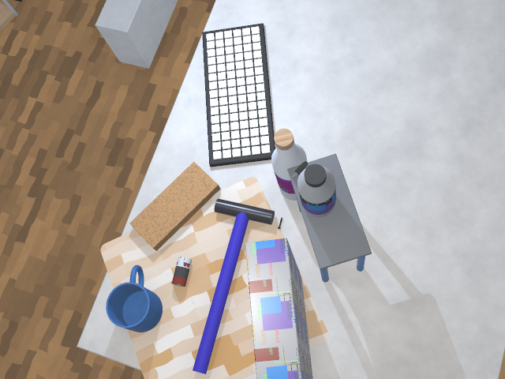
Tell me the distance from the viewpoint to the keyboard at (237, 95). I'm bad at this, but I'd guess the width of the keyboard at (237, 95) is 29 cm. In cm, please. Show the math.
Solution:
True size ≈ 12.7 cm
Opposite edges: (206, 97), (269, 92)
Size in the image = sqrt((269 - 206)^2 + (97 - 92)^2) = 63 px
Focal length ≈ 610 px
Depth = focal length * true size / size in the image = 610 * 12.7 / 63 = 123.0 cm
